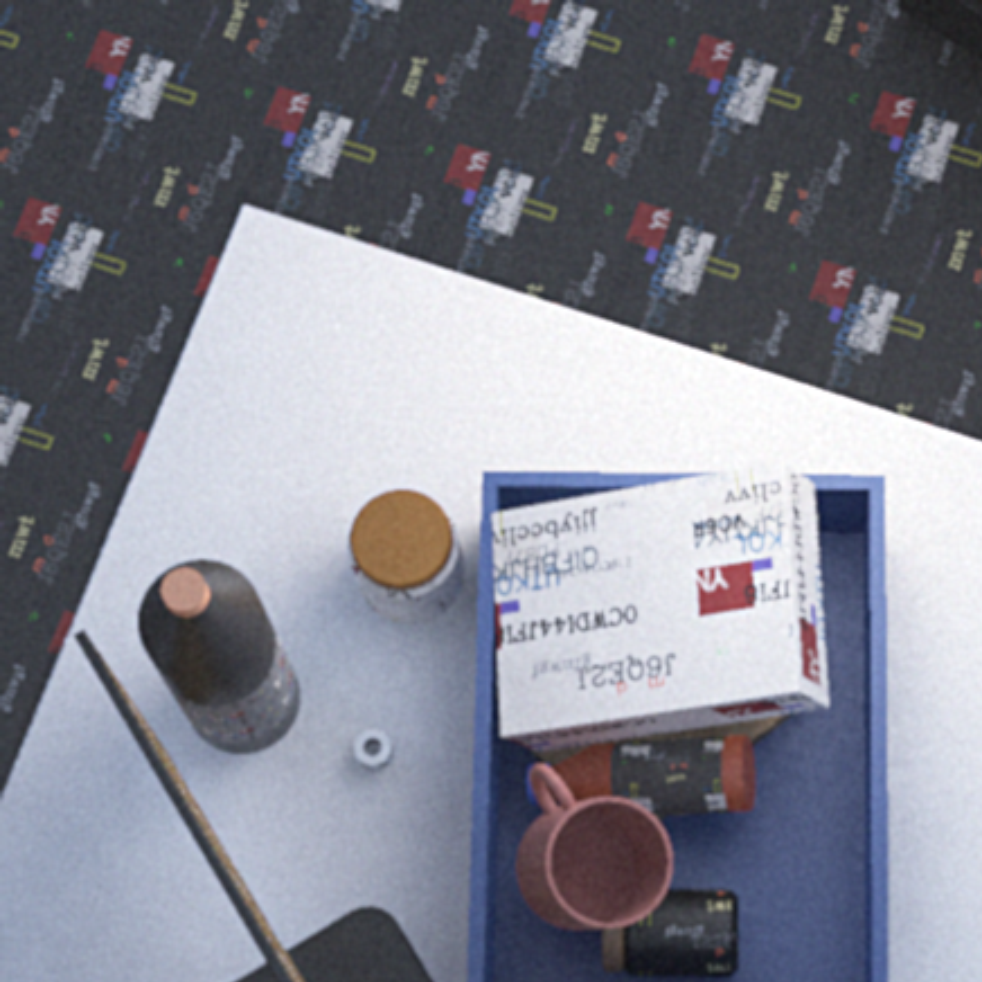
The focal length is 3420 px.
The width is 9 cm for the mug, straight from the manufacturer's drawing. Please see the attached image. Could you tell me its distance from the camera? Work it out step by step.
Actual span ≈ 9.0 cm (your figure)
Edges: (526, 836), (663, 892)
Span in the image = √((663 − 526)² + (892 − 836)²) = 148 px
Distance from the camera = focal length × actual span ÷ span in the image = 3420 × 9.0 ÷ 148 = 208.0 cm
